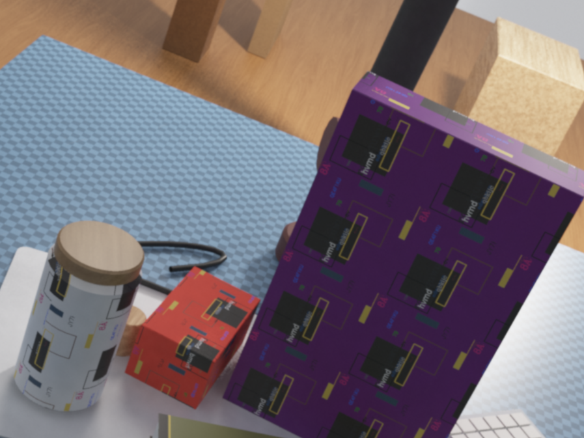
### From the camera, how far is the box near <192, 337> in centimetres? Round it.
96

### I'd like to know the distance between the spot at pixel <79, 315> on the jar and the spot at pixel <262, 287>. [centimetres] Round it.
35

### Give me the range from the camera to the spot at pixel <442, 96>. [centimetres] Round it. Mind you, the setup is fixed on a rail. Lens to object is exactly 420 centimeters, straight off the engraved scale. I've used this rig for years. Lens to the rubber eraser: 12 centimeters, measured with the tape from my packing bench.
420

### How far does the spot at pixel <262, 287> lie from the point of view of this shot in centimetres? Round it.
117

